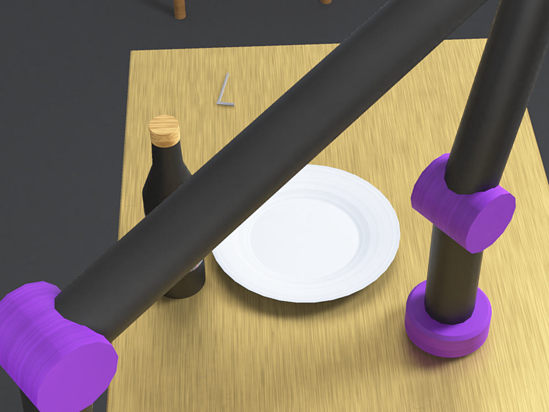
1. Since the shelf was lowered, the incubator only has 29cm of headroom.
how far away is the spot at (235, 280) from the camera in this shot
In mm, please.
Somewhere near 1383 millimetres.
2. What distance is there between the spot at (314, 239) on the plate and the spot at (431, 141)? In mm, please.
approx 228 millimetres
